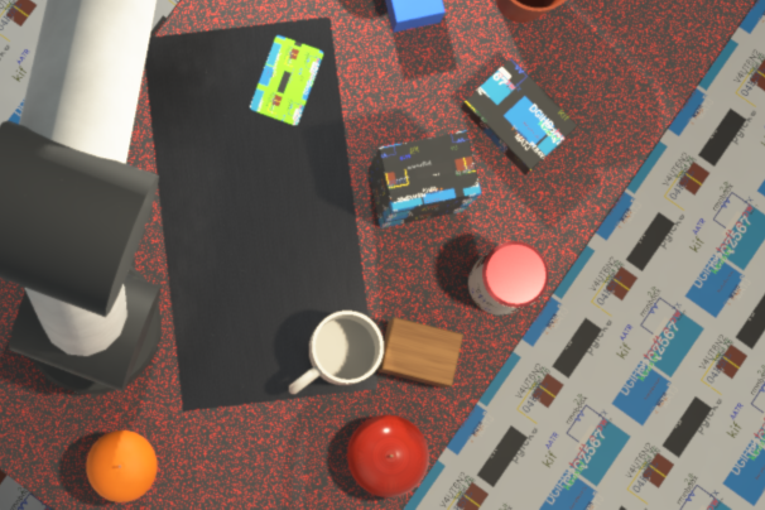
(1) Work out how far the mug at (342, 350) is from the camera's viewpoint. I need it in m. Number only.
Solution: 2.09
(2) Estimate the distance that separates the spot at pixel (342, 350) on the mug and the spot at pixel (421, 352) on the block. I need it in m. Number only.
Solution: 0.1
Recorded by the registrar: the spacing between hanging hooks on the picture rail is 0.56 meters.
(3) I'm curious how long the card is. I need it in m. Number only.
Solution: 0.08
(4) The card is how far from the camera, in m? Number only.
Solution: 2.15
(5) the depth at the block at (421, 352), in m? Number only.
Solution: 2.03
